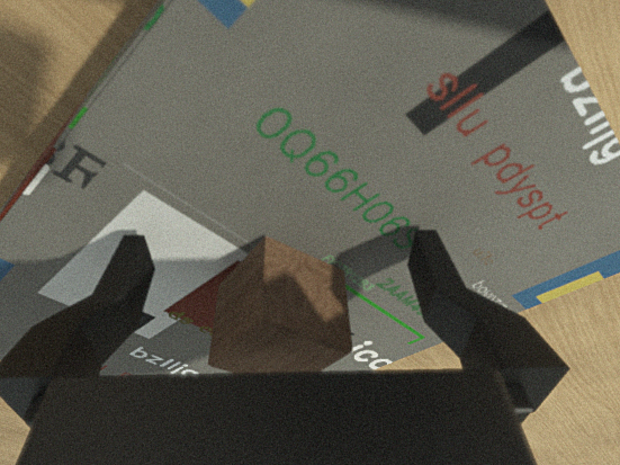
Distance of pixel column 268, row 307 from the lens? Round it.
11 cm.
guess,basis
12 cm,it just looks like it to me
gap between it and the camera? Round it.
11 cm.
